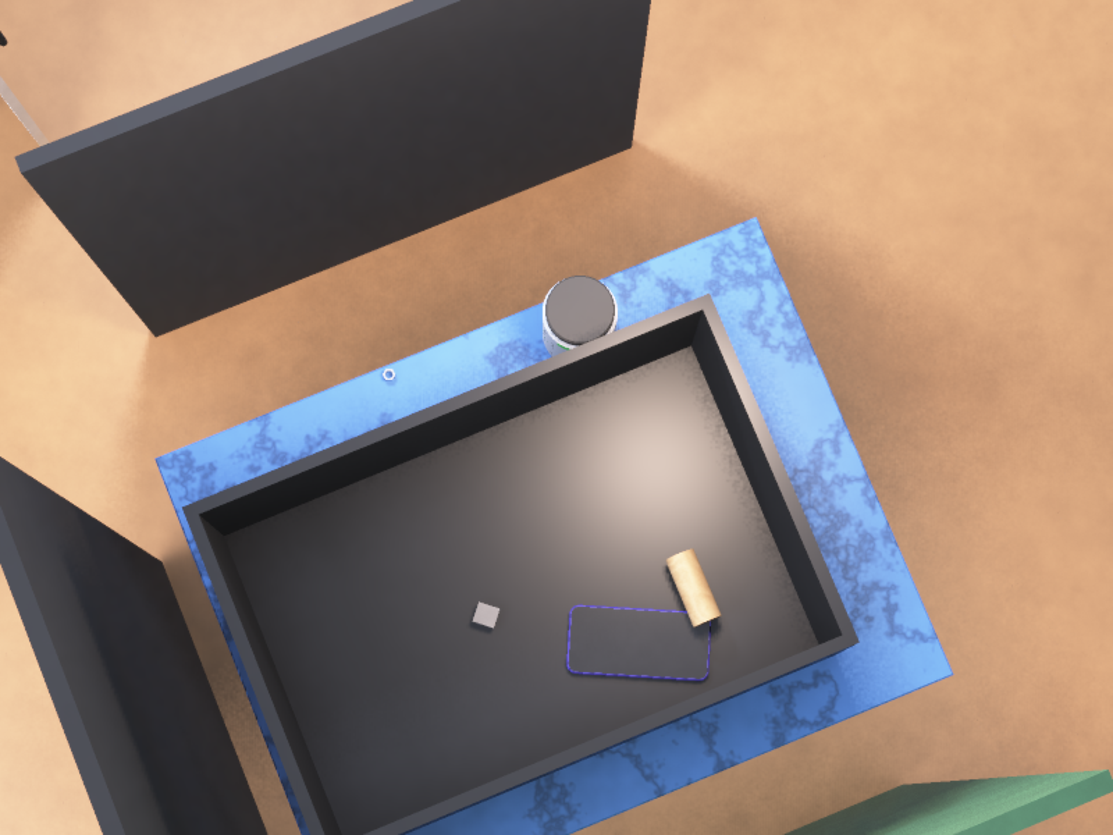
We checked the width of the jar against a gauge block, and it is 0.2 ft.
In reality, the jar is 0.2 ft wide.
